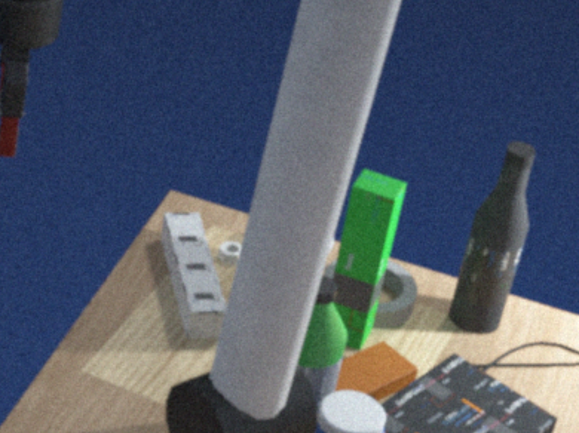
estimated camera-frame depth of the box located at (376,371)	1.8 m
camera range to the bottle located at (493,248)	1.8 m
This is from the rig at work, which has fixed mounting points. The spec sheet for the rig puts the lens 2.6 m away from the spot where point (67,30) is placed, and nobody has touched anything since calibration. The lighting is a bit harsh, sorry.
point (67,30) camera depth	2.6 m
